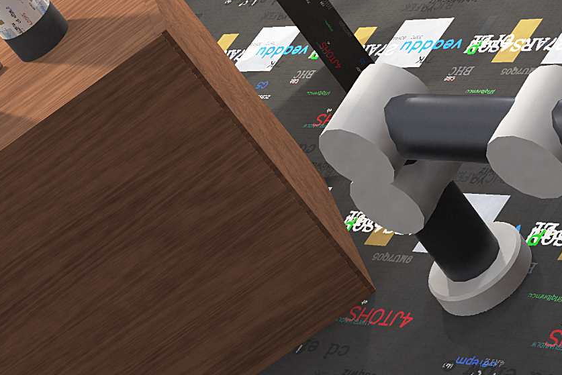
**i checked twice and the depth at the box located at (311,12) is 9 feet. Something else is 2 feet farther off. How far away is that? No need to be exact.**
11 feet

